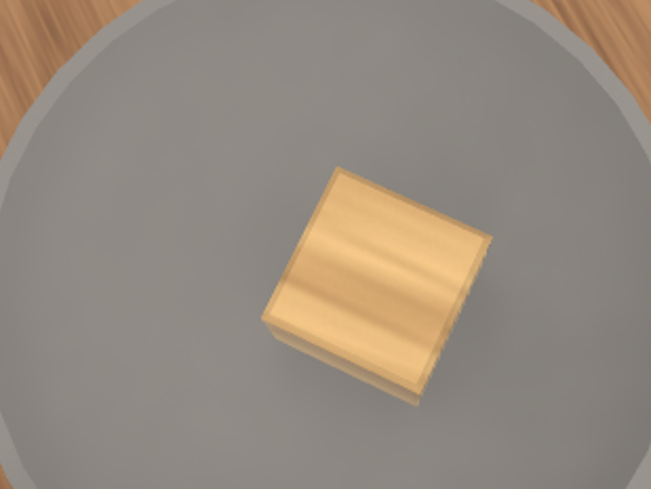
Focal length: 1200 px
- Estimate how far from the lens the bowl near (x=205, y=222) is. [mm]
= 219
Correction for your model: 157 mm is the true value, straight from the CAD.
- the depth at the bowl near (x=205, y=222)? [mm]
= 157
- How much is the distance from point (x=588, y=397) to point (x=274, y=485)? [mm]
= 40
